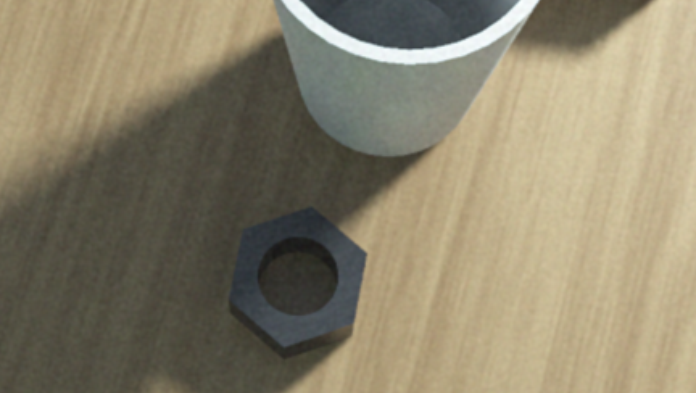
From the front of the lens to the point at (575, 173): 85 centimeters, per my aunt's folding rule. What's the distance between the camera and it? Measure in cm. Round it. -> 85 centimeters.
